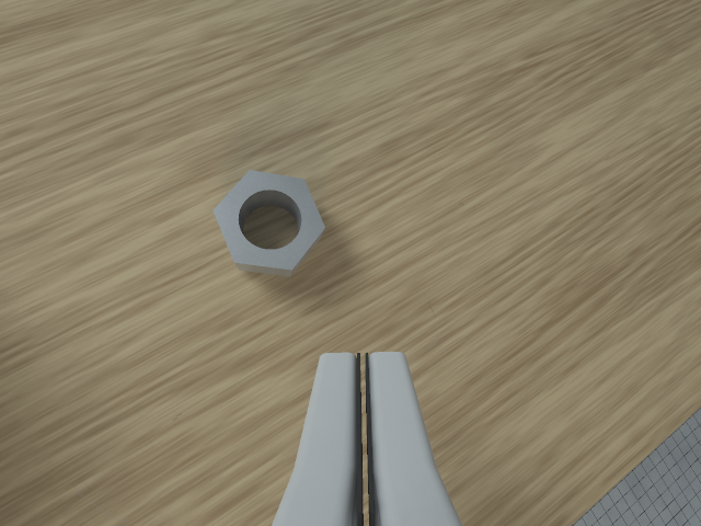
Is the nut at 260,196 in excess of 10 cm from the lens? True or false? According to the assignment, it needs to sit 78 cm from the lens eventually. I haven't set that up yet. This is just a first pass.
true
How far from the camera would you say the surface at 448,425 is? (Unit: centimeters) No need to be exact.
~14 cm
